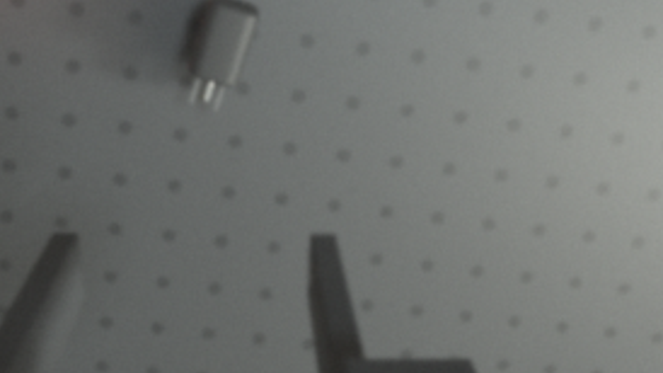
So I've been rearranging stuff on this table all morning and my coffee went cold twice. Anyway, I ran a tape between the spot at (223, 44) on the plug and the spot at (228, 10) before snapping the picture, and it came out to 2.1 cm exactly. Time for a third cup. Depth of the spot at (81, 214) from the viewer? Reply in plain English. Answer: 51.4 cm.
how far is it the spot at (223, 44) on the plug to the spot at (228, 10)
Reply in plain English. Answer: 2.1 cm
